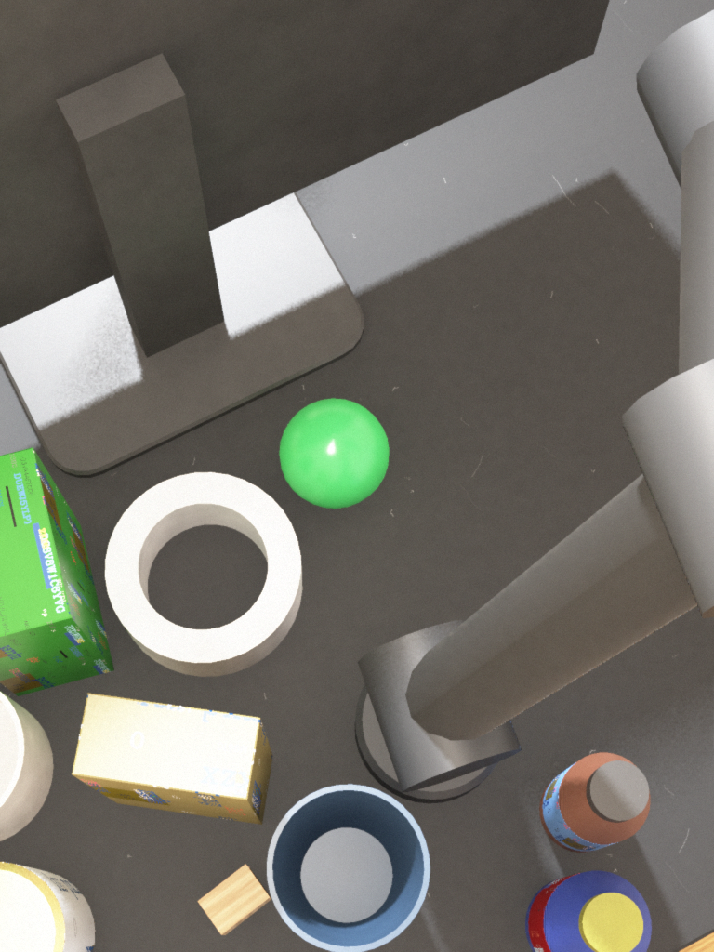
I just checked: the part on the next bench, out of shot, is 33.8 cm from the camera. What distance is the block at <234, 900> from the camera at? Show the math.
True span ≈ 3.3 cm
Edges: (210, 919), (258, 881)
Span in the image = sqrt((258 - 210)^2 + (919 - 881)^2) = 61 px
Focal length ≈ 1500 px
Depth = focal length * true span / span in the image = 1500 * 3.3 / 61 = 81.1 cm
